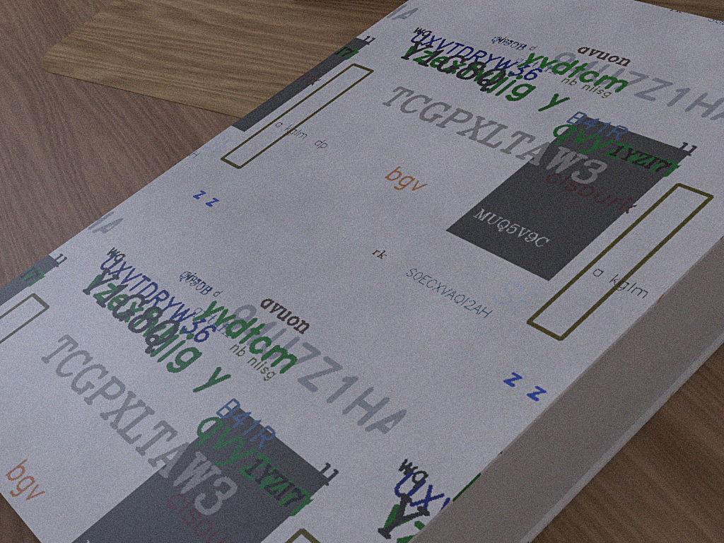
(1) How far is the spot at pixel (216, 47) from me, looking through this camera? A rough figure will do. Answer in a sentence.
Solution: Along the camera's viewing axis, the spot at pixel (216, 47) is 18 inches out.
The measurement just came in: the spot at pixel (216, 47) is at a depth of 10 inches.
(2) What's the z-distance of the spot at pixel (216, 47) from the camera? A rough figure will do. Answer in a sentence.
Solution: In camera coordinates, the spot at pixel (216, 47) has a depth of 10 inches.
